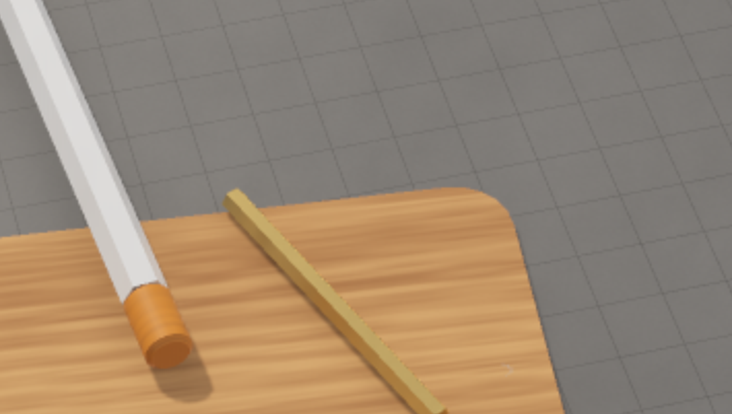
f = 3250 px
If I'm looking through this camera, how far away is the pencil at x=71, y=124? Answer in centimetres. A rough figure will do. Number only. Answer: 60
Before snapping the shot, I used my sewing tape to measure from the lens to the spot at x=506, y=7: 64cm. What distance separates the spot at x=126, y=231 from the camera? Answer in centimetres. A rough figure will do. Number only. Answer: 59
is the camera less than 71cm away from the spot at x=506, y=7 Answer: yes
